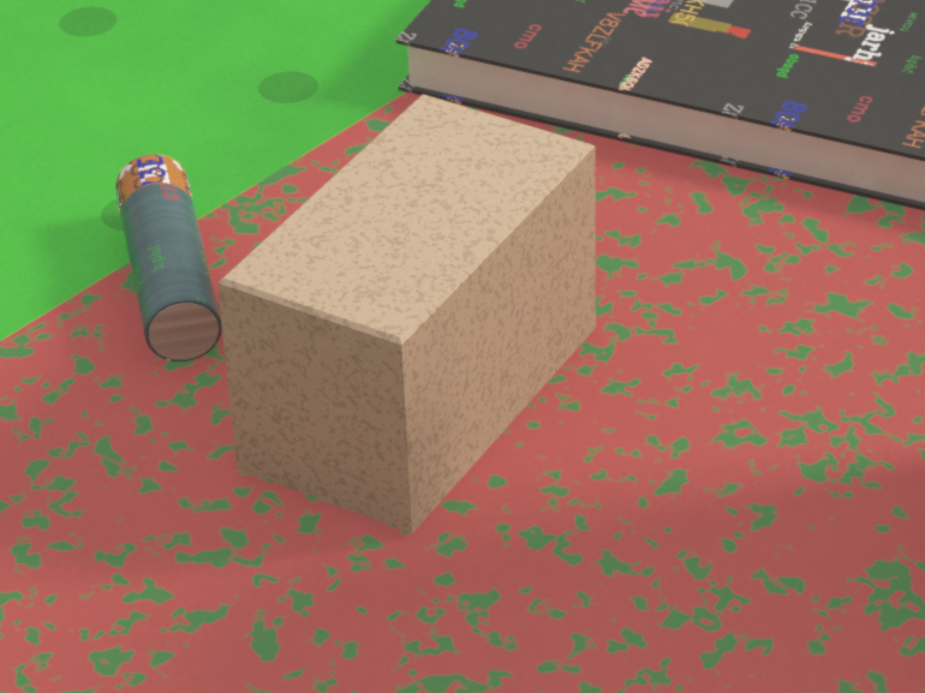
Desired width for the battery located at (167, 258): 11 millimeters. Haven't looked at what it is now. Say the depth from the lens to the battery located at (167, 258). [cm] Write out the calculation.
True span: about 1.4 cm
Opposite edges: (131, 266), (203, 249)
Apparent span = sqrt((203 - 131)^2 + (266 - 249)^2) = 74 px
Focal length: about 2850 px
Distance = focal length * true span / apparent span = 2850 * 1.4 / 74 = 53.9 cm
